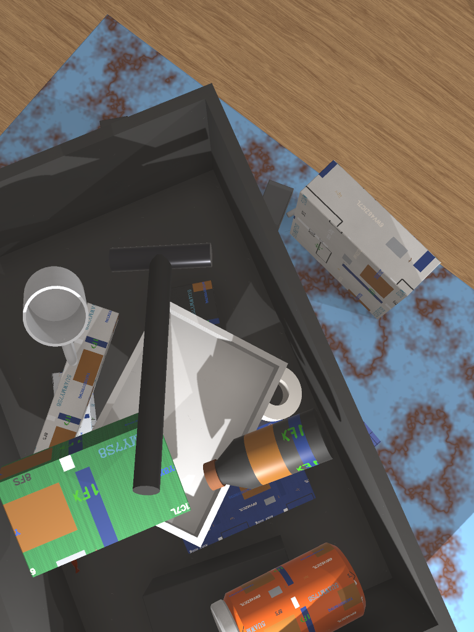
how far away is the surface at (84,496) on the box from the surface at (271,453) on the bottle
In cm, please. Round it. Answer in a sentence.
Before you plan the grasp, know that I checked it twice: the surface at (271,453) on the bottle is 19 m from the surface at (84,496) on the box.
About 19 cm, going by the photo. Is 19 m a typo?
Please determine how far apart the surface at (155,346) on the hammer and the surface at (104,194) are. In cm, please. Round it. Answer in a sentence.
I'd say 27 cm.
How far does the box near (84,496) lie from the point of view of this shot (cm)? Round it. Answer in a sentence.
The depth is 70 cm.
